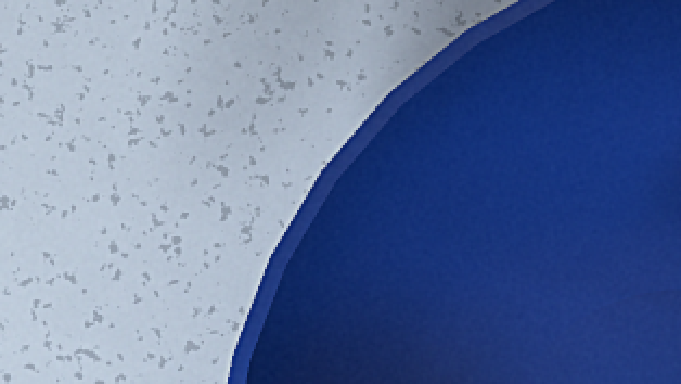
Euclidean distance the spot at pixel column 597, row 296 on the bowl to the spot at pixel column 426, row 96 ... 7 cm
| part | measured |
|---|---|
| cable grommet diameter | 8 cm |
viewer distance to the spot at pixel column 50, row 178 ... 21 cm
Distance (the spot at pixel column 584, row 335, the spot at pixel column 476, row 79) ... 7 cm
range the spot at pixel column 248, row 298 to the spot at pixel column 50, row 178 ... 5 cm
